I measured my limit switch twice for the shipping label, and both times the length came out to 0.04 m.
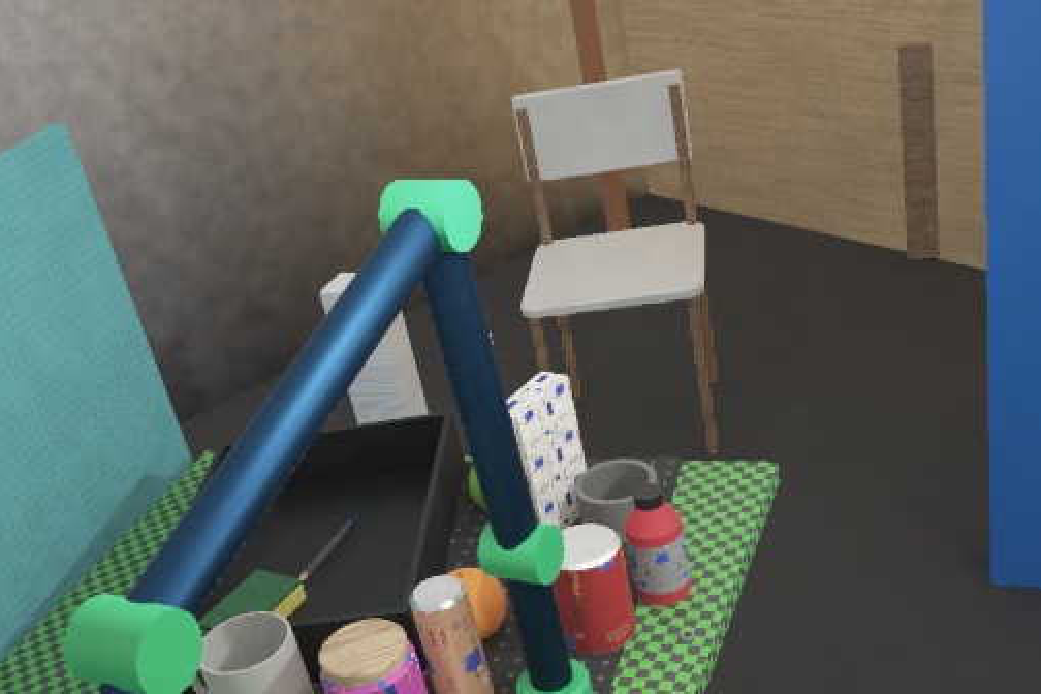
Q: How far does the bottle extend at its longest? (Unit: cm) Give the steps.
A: Depth ≈ 133.8 cm
Endpoints: (646, 483), (666, 604)
Size in the image = √((666 - 646)² + (604 - 483)²) = 123 px
Focal length ≈ 1350 px
Real size = depth · size in the image / focal length = 133.8 · 123 / 1350 = 12.2 cm
